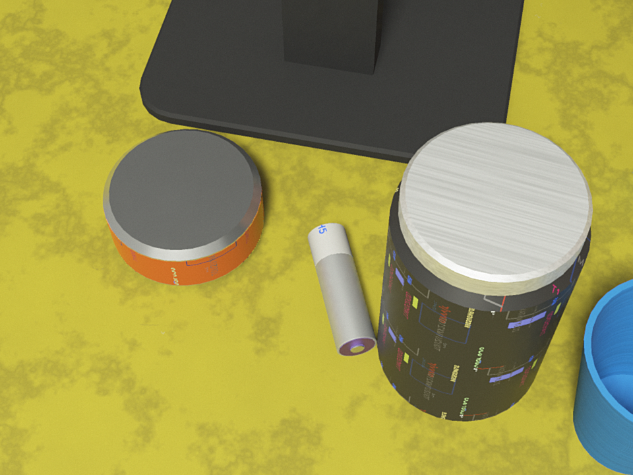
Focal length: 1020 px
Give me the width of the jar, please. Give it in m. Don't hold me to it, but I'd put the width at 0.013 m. 0.082 m
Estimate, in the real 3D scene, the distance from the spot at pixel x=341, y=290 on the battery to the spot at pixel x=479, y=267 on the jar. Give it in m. 0.145 m
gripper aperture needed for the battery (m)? 0.02 m
